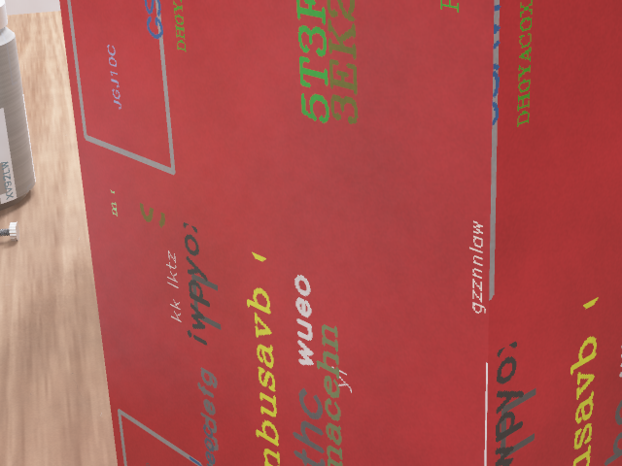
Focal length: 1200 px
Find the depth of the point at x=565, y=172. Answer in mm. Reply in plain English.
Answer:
That's 246 millimetres.
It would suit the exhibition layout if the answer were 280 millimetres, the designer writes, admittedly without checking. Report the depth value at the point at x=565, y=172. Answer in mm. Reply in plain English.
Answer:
246 millimetres from the camera.
